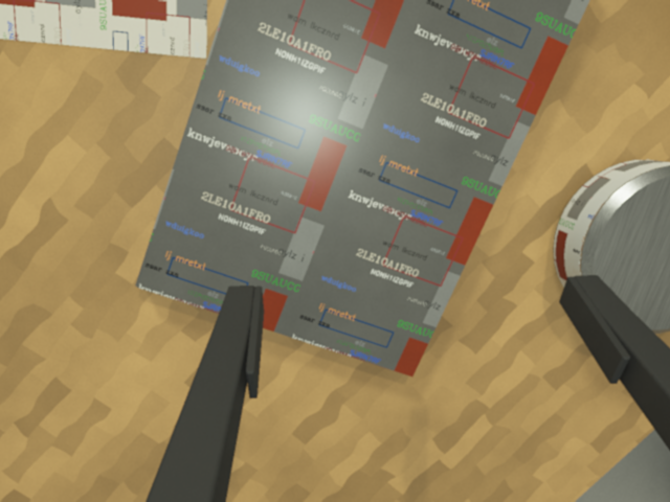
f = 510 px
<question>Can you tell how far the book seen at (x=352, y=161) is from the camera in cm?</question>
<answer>24.1</answer>
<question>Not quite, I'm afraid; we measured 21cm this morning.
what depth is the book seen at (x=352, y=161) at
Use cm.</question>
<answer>21</answer>
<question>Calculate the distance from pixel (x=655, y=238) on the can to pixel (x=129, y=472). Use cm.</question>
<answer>26.3</answer>
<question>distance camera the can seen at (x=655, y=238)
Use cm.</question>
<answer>20.9</answer>
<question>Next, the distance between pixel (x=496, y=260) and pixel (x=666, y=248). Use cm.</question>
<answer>6.7</answer>
